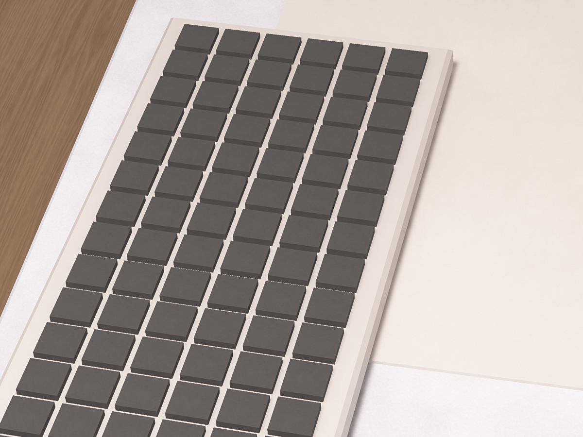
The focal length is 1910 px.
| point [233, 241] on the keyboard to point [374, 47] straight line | 0.136 m |
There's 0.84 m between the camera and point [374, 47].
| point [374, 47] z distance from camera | 0.84 m |
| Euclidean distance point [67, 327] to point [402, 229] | 0.141 m |
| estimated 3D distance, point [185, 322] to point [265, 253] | 0.047 m |
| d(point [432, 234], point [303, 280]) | 0.069 m |
